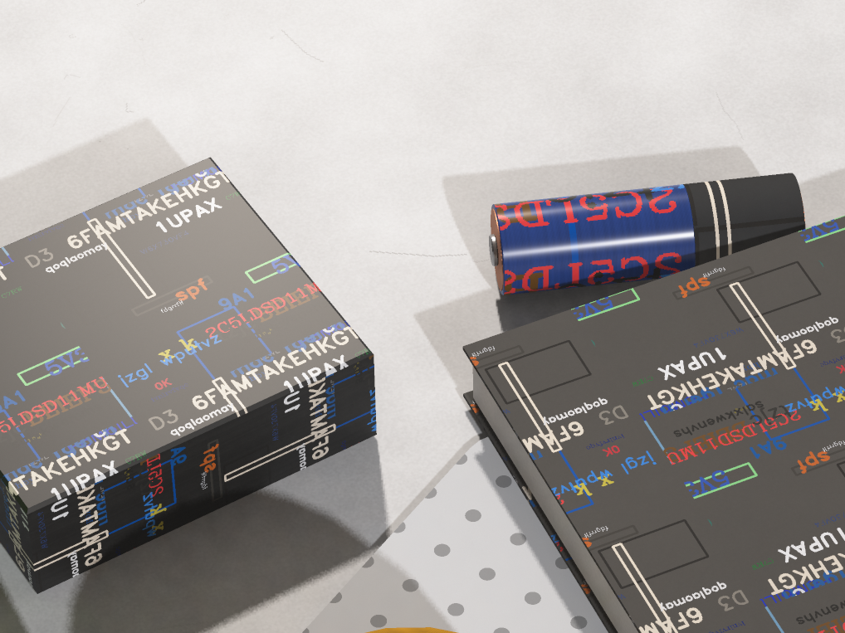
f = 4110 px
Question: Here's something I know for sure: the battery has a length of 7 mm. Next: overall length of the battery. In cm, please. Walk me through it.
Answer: 7 mm can't be right, so I'll go by the picture.
Depth ≈ 93.3 cm
Edges: (490, 250), (804, 216)
Apparent size = √((804 − 490)² + (250 − 216)²) = 316 px
Actual size = depth × apparent size / focal length = 93.3 × 316 / 4110 = 7.2 cm
